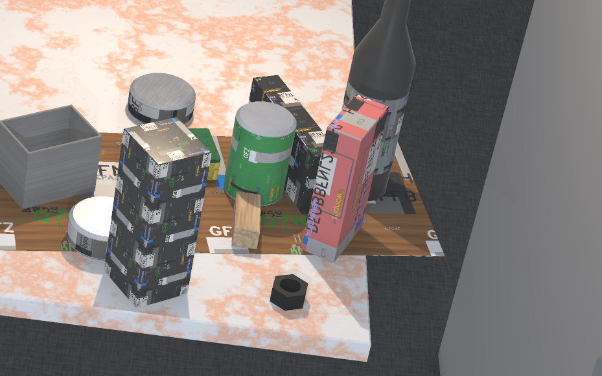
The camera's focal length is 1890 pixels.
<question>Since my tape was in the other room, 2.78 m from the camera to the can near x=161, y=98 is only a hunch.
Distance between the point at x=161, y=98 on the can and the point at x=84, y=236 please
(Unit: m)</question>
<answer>0.31 m</answer>
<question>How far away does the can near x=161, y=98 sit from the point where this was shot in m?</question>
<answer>2.41 m</answer>
